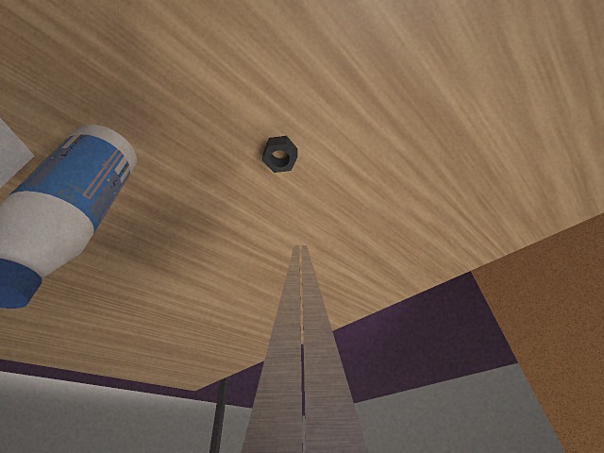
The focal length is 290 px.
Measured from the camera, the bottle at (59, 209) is 16.9 cm away.
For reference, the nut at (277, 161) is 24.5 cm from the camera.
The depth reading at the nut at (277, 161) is 24.5 cm.
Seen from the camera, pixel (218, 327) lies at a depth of 49.6 cm.
